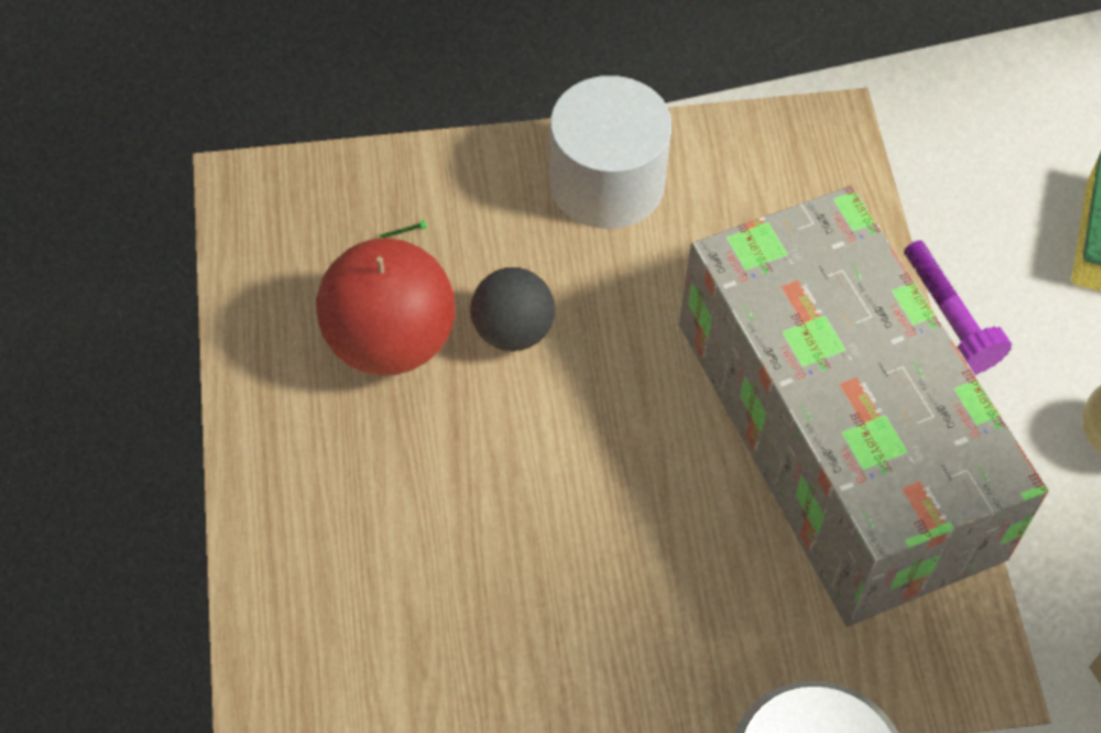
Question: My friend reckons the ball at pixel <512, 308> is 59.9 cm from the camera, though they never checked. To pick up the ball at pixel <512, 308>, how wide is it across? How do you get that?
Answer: Distance from the camera ≈ 83.4 cm
Opposite edges: (471, 309), (553, 309)
Span in pixels = 553 − 471 = 82 px
Focal length ≈ 1740 px
Real span = distance from the camera × span in pixels ÷ focal length = 83.4 × 82 ÷ 1740 = 3.9 cm
